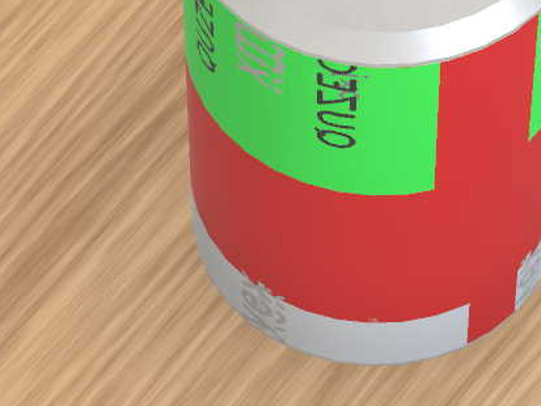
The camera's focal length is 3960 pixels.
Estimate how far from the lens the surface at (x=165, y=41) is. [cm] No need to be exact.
83 centimeters

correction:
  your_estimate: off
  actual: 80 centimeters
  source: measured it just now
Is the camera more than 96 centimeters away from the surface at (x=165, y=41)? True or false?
false

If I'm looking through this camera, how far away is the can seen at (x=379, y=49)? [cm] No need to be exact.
67 centimeters

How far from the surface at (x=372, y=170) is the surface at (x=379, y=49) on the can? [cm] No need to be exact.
3 centimeters

